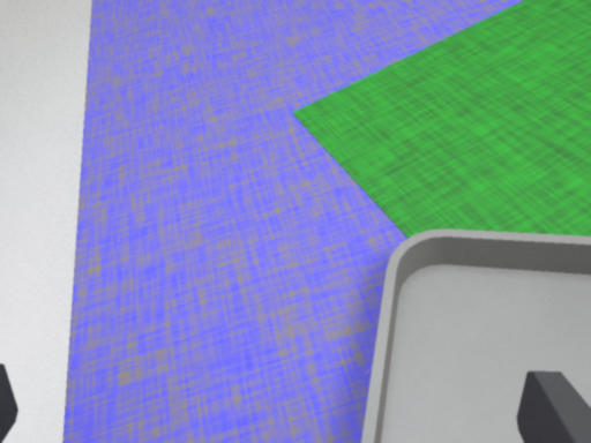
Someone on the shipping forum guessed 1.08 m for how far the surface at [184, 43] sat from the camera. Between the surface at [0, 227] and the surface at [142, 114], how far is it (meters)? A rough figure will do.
1.32 m

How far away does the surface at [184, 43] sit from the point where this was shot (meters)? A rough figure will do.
0.49 m

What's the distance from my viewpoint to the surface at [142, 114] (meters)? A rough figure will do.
0.43 m

